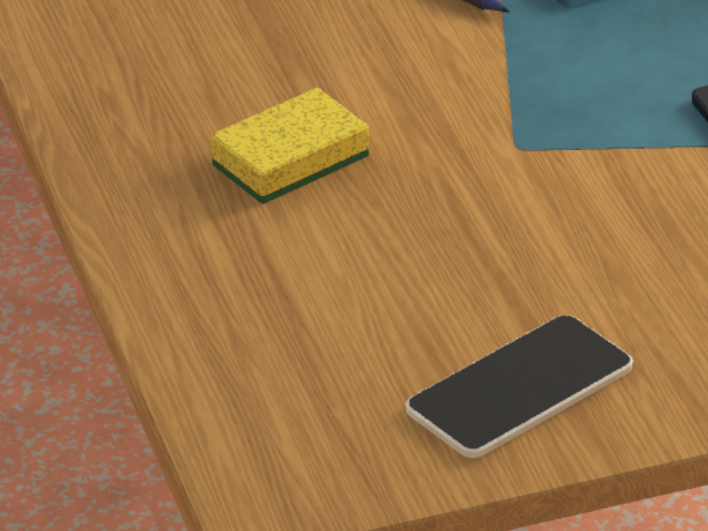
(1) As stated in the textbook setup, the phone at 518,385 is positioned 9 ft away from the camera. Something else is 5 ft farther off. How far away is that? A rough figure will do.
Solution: 14 ft
